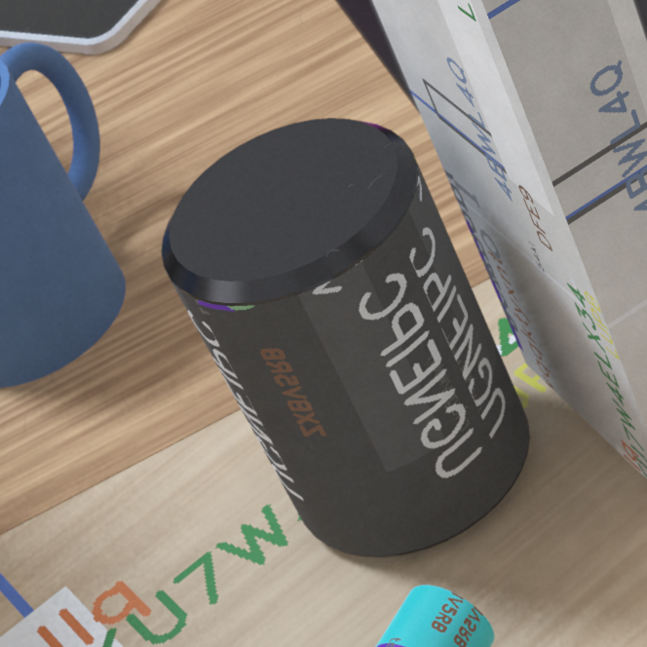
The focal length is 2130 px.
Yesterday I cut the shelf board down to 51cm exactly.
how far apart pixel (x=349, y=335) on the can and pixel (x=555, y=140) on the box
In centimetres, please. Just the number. 8.3
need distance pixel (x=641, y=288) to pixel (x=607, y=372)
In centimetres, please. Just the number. 3.6
